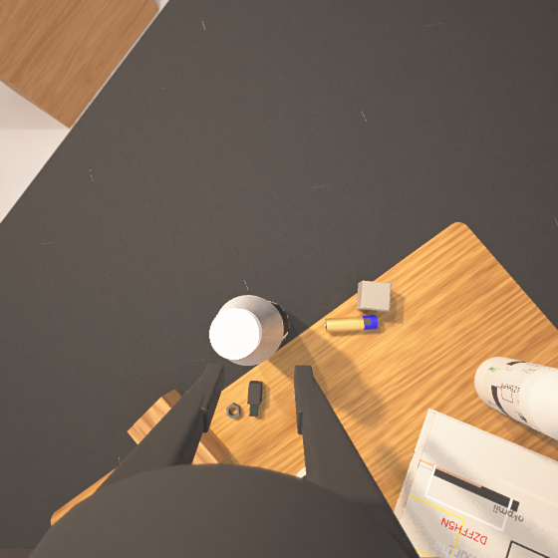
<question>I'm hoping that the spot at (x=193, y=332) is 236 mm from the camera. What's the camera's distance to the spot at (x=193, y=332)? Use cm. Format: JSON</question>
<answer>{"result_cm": 32}</answer>
